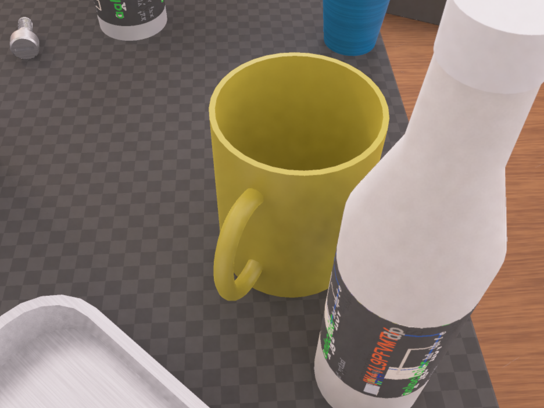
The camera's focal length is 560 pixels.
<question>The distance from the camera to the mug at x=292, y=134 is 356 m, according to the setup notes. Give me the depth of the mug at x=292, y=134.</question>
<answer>356 m can't be right. It looks like about 356 mm.</answer>
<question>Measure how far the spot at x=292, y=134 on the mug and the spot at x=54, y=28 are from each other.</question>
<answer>Around 287 mm, point to point.</answer>
